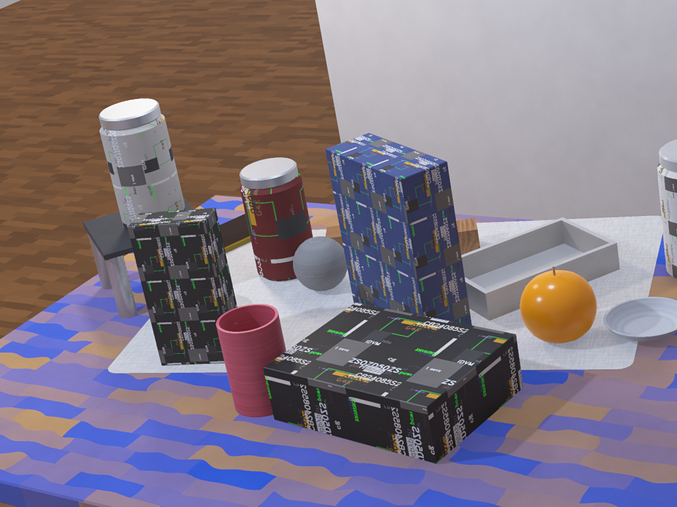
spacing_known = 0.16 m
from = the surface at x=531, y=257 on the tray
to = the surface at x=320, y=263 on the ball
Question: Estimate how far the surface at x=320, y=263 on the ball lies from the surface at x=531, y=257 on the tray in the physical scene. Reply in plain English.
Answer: I get 0.16 m.

